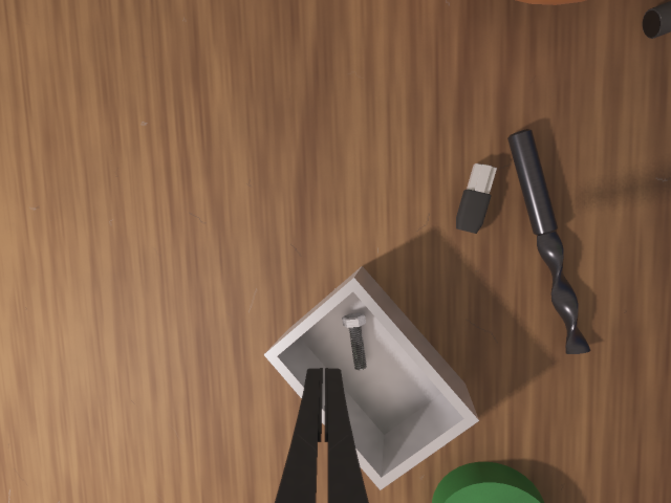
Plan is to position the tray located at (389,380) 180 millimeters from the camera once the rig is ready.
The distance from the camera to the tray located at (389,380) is 245 millimeters.
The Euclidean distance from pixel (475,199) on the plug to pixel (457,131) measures 42 millimeters.
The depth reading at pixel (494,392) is 238 millimeters.
